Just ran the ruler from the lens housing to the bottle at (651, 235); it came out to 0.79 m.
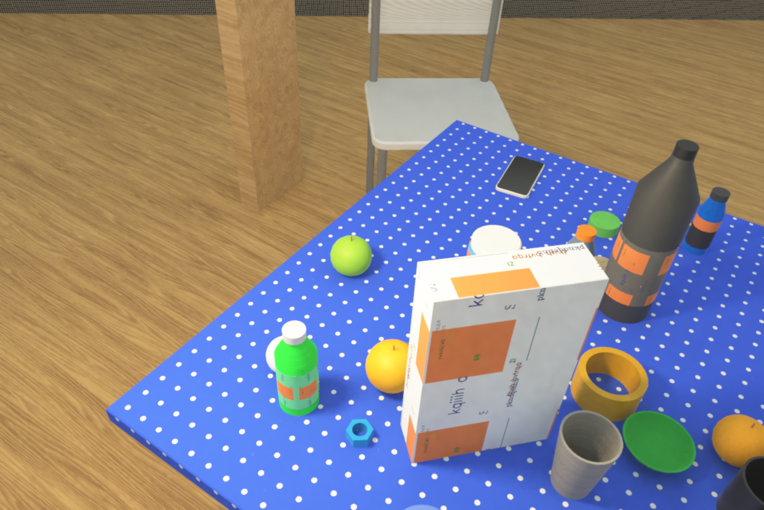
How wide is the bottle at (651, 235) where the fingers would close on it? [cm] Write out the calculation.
Depth ≈ 79.0 cm (your figure)
Edges: (624, 217), (680, 243)
Size in pixels = √((680 - 624)² + (243 - 217)²) = 62 px
Focal length ≈ 630 px
True size = depth · size in pixels / focal length = 79.0 · 62 / 630 = 7.8 cm
